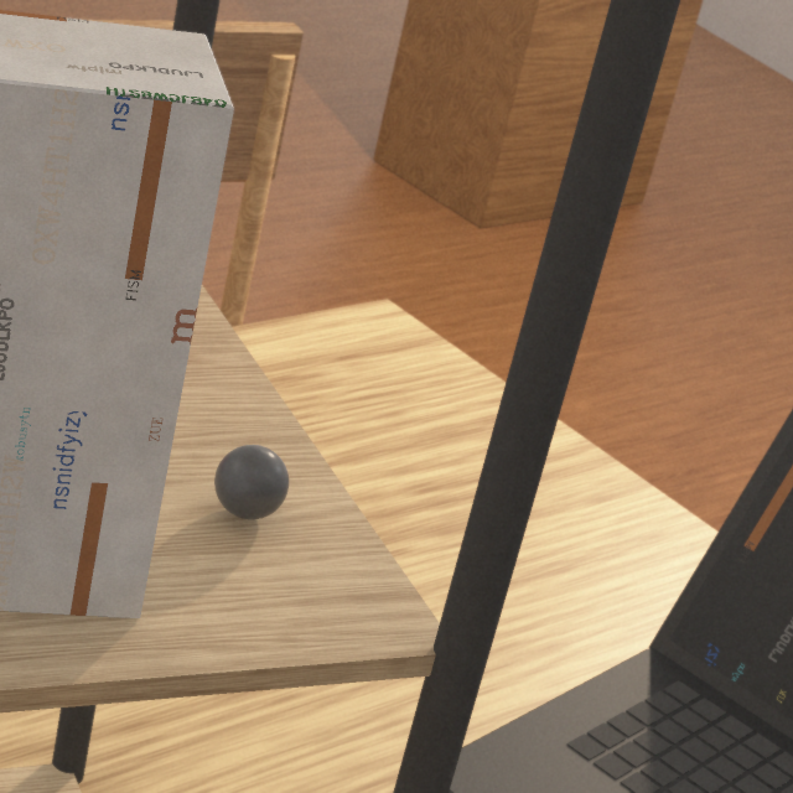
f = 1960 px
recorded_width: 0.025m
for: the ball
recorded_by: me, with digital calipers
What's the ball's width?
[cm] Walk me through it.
Actual size ~ 2.5 cm, as given
There's nothing to calculate: the width is 2.5 cm.
